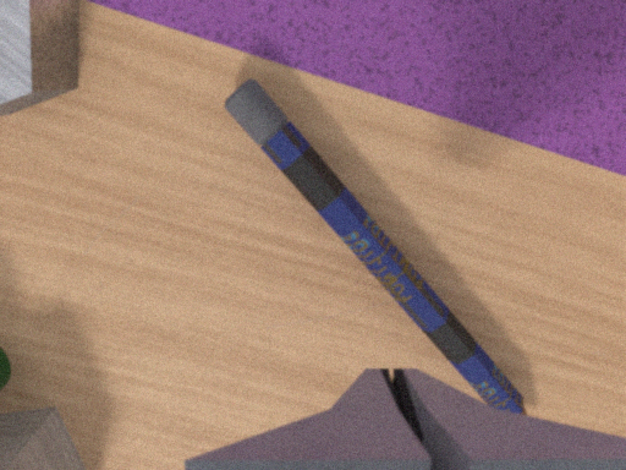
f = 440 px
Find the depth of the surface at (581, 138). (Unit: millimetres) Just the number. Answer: 121
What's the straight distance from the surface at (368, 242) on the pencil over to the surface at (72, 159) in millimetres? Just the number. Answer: 88
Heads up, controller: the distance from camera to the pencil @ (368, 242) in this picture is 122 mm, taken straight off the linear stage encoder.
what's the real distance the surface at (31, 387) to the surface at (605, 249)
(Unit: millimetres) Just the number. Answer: 195
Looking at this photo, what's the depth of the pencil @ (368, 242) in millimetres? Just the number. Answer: 122
